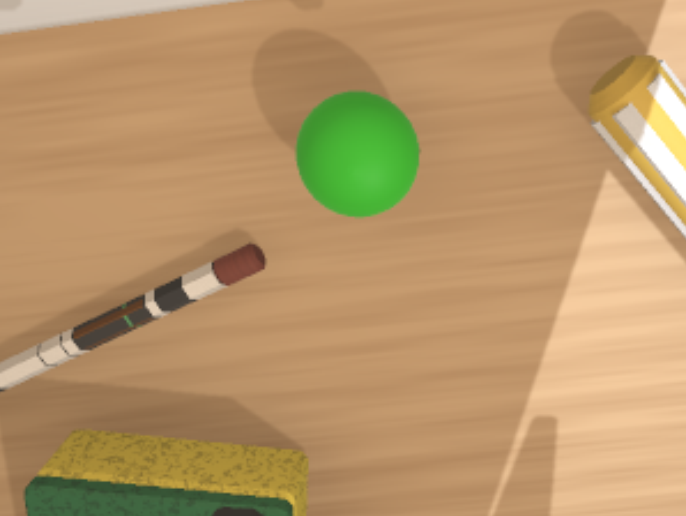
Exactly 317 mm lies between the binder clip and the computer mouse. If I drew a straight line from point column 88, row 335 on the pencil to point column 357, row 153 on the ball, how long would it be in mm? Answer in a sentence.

Measured point to point, point column 88, row 335 on the pencil and point column 357, row 153 on the ball are 94 mm apart.

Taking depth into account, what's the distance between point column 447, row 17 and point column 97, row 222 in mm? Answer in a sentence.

Measured in 3D, the distance from point column 447, row 17 to point column 97, row 222 is 101 mm.

